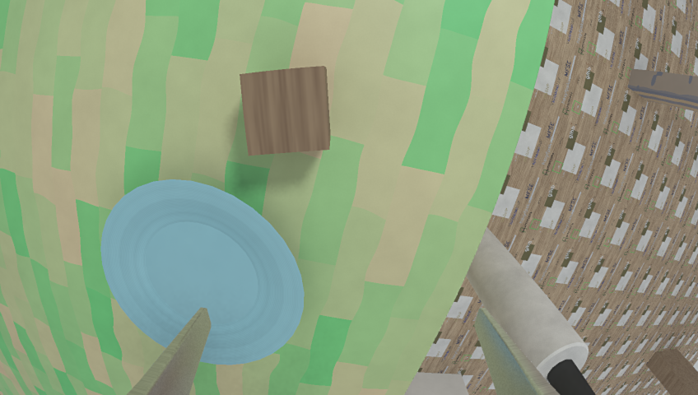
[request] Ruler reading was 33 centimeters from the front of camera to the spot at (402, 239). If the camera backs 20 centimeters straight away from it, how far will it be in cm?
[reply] 53 centimeters
